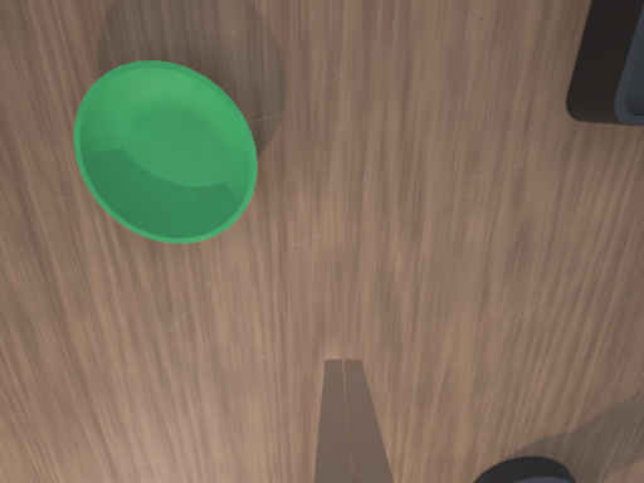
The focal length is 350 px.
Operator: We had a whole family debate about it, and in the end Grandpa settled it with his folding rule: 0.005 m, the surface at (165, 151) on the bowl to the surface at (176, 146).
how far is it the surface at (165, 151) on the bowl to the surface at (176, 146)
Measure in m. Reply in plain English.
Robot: According to the information above, 0.005 m.
